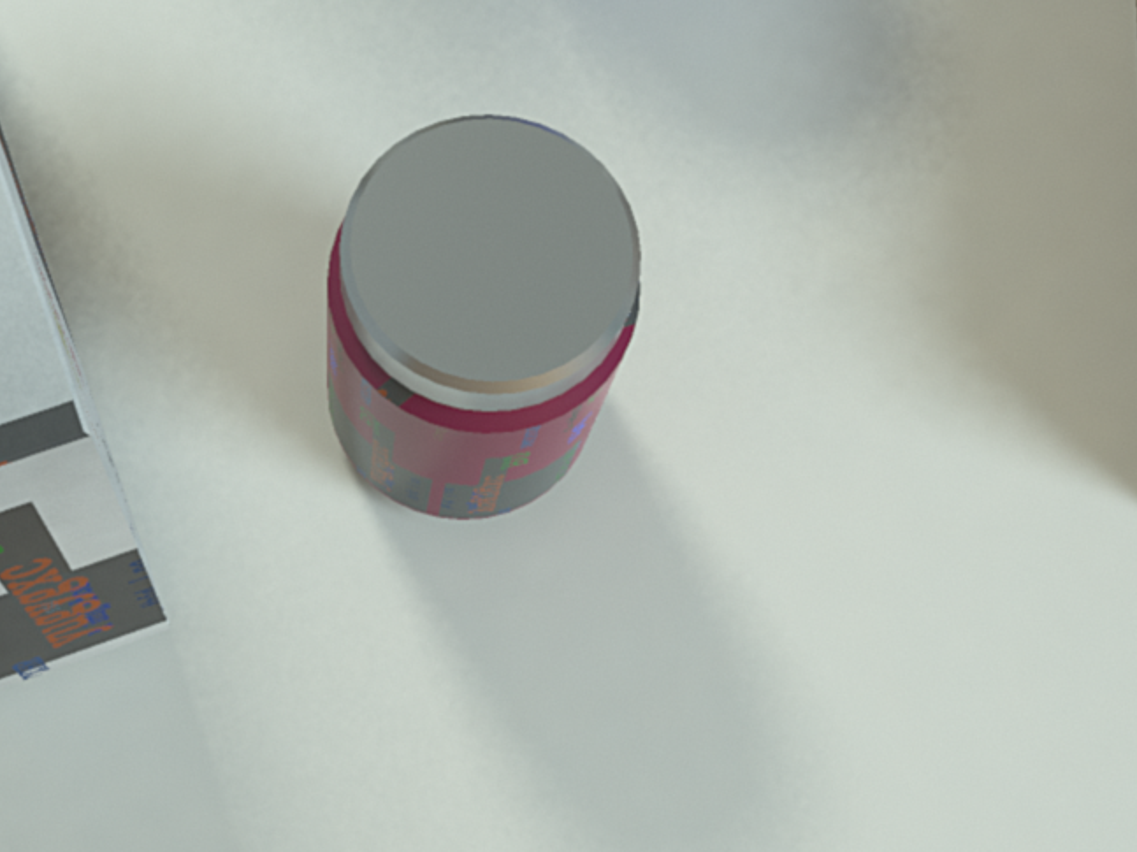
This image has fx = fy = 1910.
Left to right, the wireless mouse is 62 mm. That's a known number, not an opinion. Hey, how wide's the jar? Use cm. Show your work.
Depth ≈ 39.0 cm
Edge pixels: (327, 317), (637, 317)
Size in pixels = 637 - 327 = 310 px
True size = depth · size in pixels / focal length = 39.0 · 310 / 1910 = 6.3 cm
